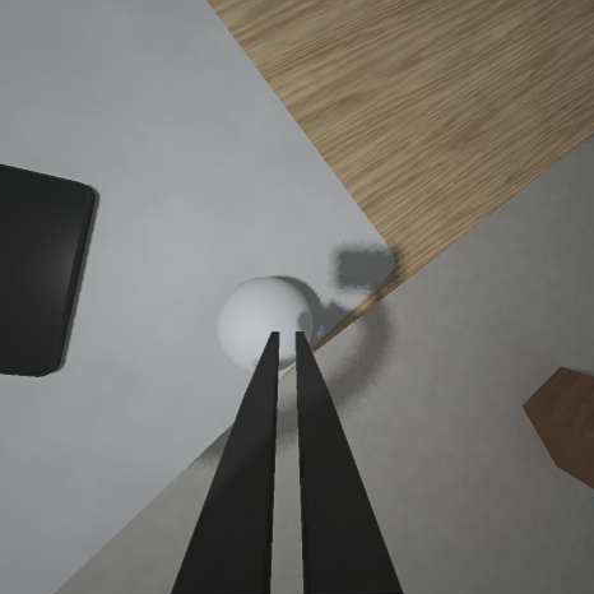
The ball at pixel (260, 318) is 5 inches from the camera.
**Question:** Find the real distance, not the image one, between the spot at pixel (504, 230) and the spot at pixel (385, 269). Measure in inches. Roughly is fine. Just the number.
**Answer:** 41

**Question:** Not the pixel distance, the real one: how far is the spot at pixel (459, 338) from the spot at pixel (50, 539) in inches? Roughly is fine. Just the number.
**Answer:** 42

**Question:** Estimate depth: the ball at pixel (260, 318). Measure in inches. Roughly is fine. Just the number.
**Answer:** 5

